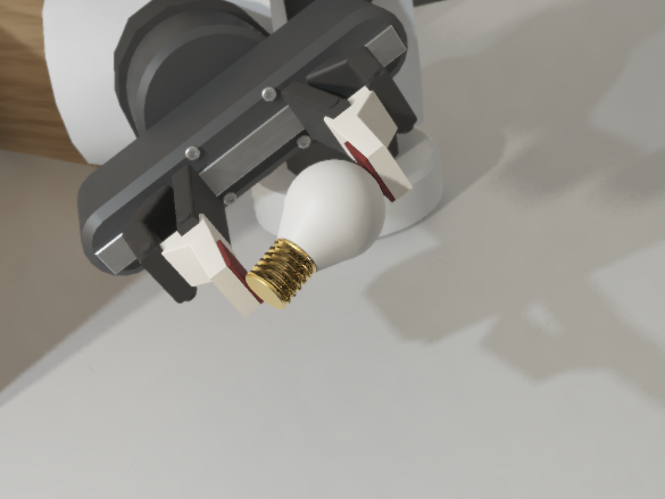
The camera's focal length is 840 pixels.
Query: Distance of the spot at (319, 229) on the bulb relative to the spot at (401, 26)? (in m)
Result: Approximately 0.118 m.
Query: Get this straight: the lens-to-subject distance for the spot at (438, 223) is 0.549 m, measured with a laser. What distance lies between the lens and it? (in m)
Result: 0.549 m.
